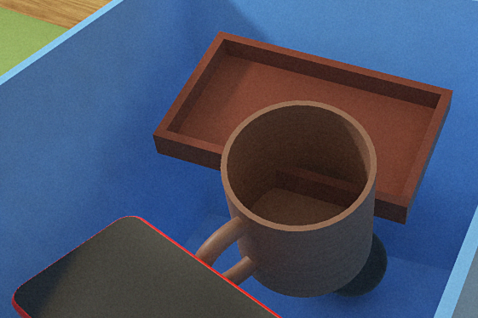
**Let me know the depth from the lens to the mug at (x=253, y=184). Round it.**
47 centimeters

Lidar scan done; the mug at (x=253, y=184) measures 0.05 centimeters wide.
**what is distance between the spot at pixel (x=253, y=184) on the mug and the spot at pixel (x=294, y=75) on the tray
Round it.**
10 centimeters

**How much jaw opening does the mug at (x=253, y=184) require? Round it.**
That 0.05 centimeters doesn't fit this picture. I'd estimate 8 centimeters.

